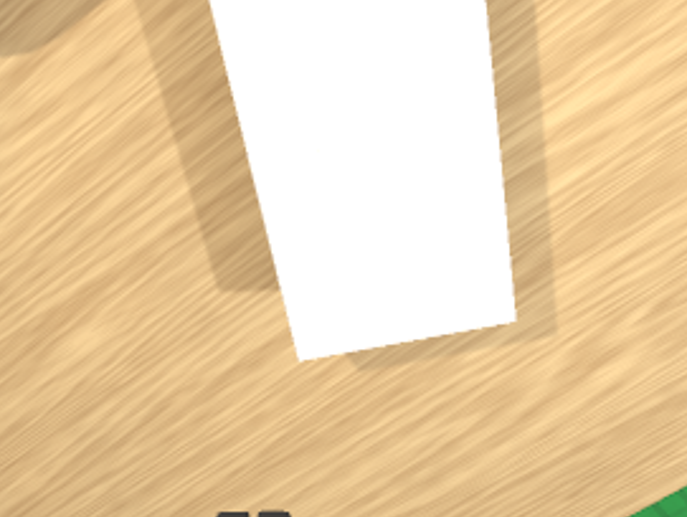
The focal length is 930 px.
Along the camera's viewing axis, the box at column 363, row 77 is 349 mm out.
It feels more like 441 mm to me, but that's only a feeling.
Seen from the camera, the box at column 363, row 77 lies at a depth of 349 mm.
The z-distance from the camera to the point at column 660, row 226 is 466 mm.
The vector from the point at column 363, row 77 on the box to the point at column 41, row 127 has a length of 157 mm.
